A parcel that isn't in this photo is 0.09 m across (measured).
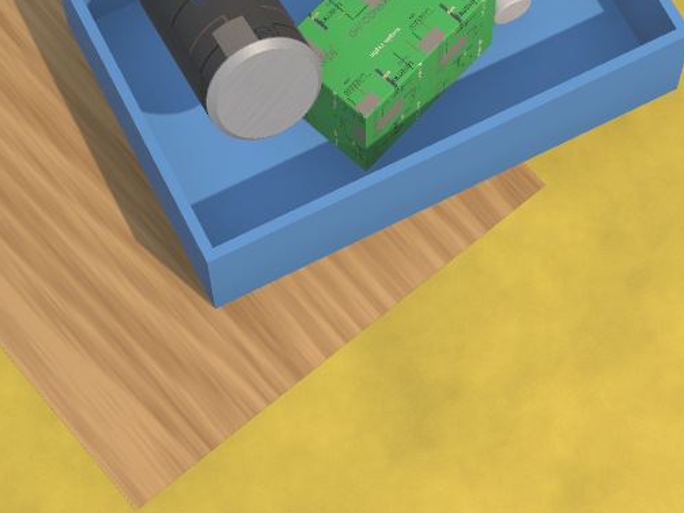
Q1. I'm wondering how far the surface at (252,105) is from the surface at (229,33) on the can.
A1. 0.04 m

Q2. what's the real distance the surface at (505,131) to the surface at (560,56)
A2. 0.1 m

